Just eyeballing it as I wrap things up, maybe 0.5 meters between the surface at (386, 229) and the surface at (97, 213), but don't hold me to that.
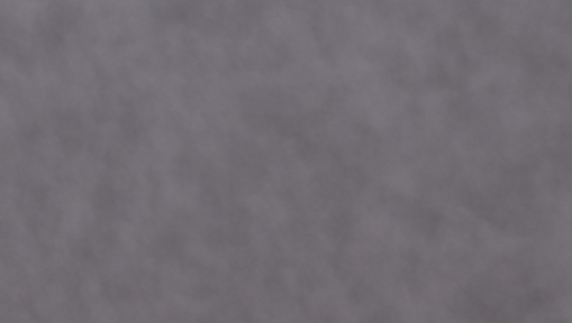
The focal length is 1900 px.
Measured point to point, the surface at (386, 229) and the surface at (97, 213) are 0.35 meters apart.
